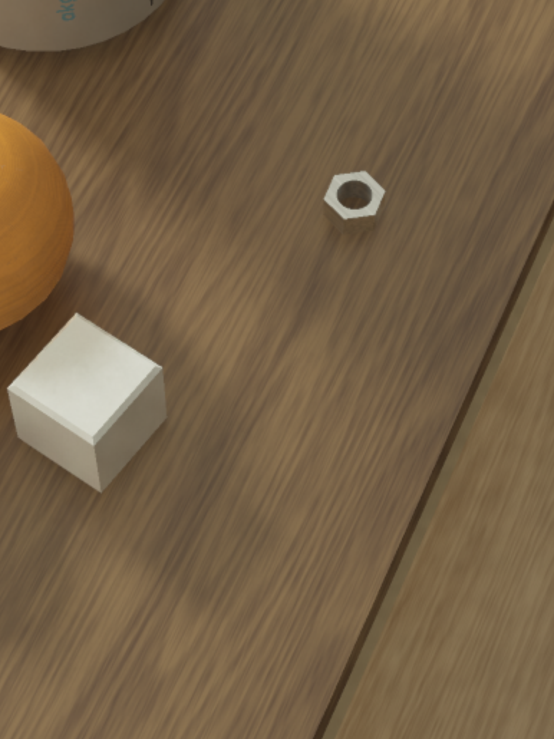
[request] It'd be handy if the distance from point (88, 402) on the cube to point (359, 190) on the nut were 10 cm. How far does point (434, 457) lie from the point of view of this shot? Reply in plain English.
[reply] Estimated at 57.8 cm.
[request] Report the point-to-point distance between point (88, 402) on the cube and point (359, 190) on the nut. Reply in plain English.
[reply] About 12 cm, straight-line.
